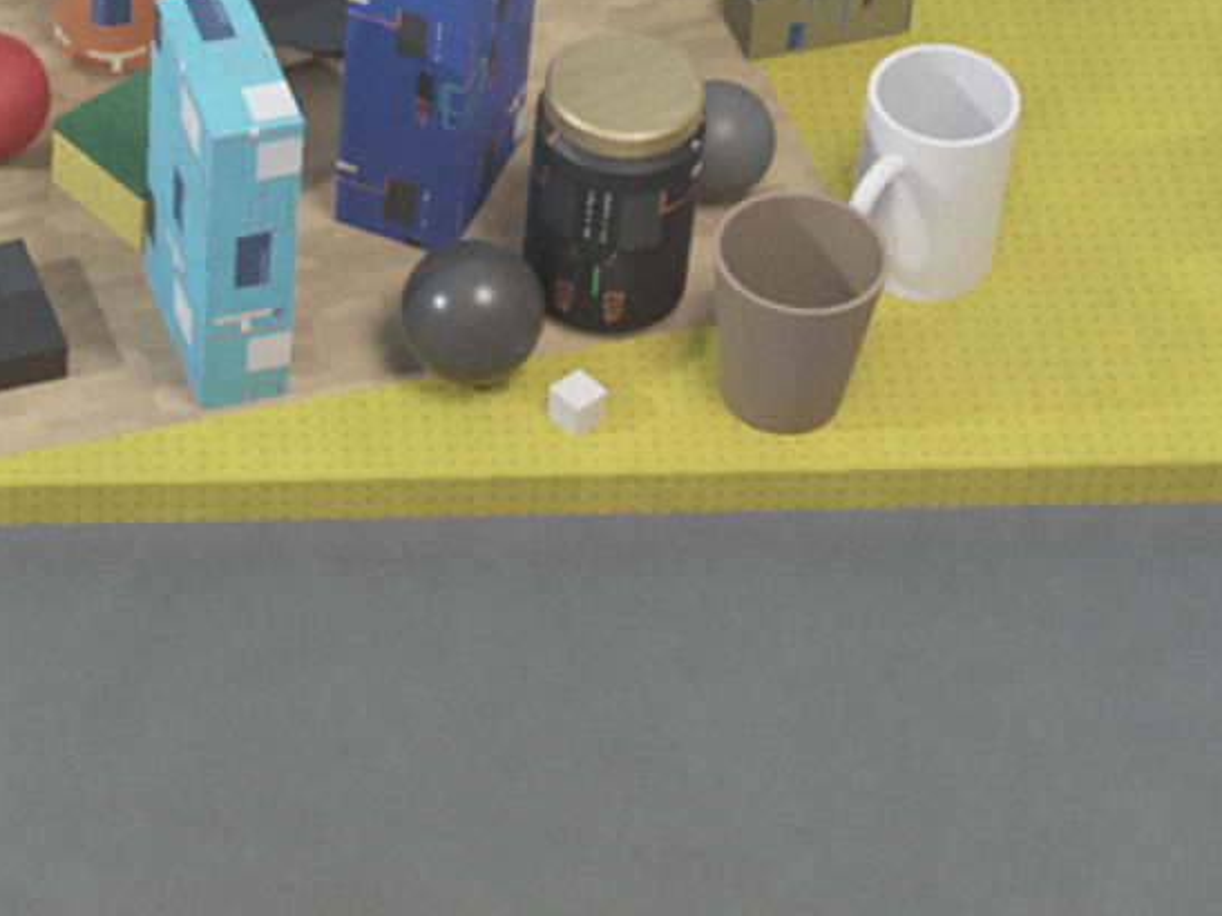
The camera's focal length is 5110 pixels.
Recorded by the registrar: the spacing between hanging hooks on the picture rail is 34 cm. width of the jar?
8 cm.
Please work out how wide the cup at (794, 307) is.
7 cm.
